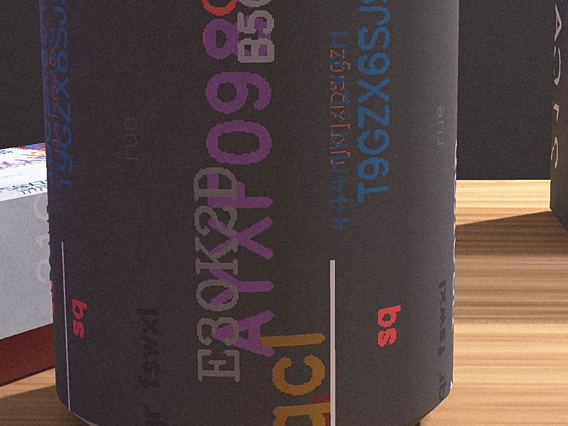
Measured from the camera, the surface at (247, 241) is 0.199 m away.
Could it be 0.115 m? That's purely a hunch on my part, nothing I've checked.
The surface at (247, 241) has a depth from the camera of 0.199 m.
